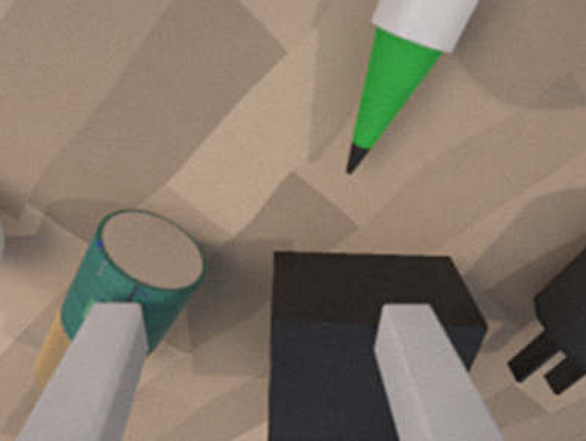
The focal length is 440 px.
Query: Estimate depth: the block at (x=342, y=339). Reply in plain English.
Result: Somewhere near 9.6 cm.
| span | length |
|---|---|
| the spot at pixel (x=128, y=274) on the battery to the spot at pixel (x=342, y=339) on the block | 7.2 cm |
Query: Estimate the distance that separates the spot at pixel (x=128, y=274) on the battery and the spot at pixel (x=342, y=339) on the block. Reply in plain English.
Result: No need to estimate: it's 7.2 cm.
